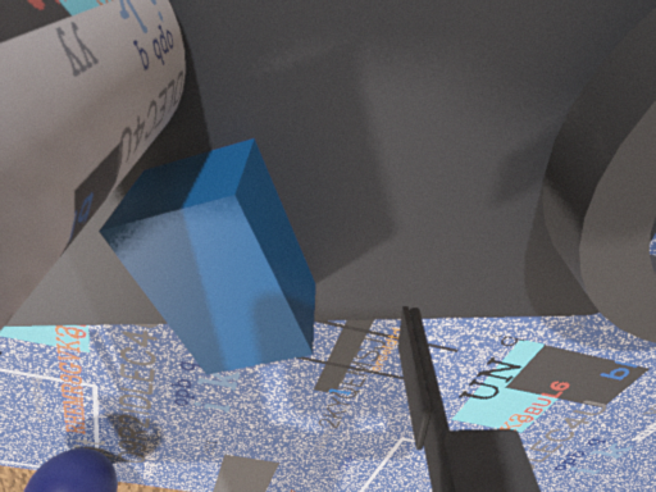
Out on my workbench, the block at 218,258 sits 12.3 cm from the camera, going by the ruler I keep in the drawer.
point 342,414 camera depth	23.6 cm
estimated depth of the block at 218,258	12.3 cm
